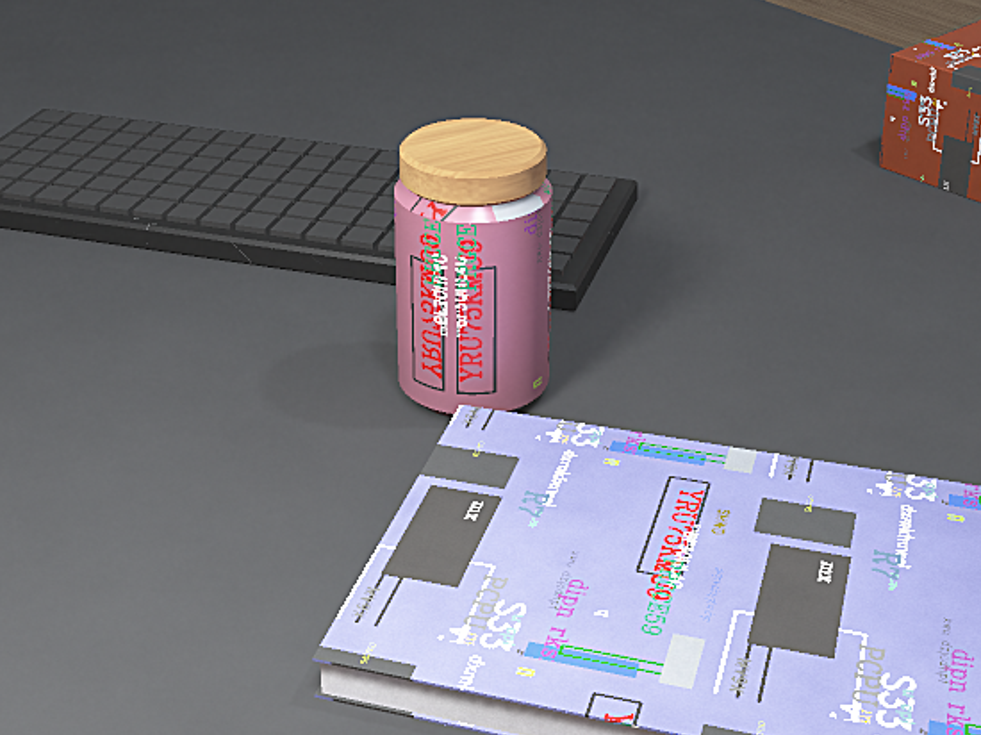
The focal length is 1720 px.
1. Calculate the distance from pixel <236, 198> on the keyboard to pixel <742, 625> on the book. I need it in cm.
40.1 cm.
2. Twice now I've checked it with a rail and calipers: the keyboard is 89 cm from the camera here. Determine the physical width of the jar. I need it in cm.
6.3 cm.
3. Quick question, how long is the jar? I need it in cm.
11.8 cm.
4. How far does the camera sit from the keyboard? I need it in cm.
89 cm.
